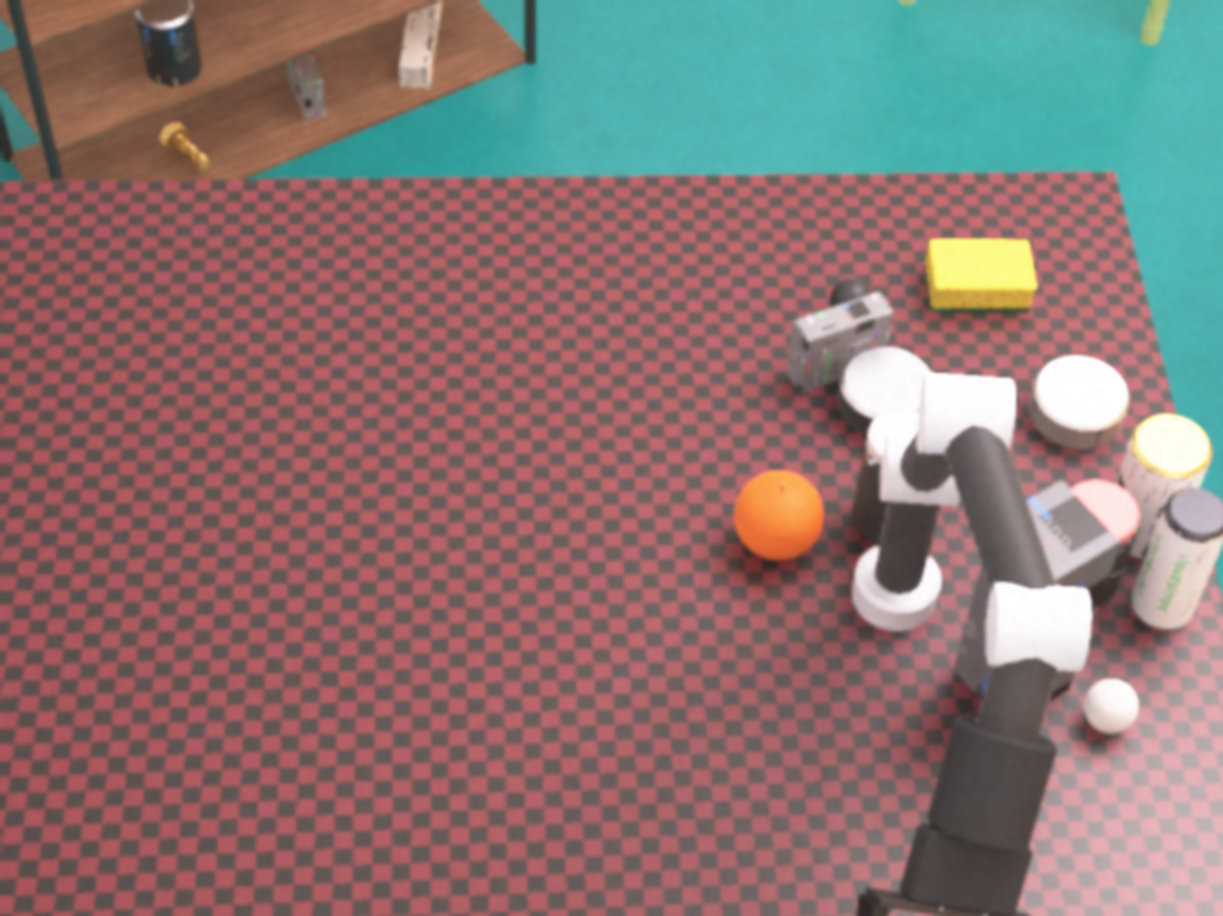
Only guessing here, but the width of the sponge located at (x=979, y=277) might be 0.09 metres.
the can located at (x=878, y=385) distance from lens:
1.97 metres.
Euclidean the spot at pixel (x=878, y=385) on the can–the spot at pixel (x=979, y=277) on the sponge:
0.17 metres.
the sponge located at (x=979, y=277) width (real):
0.07 metres.
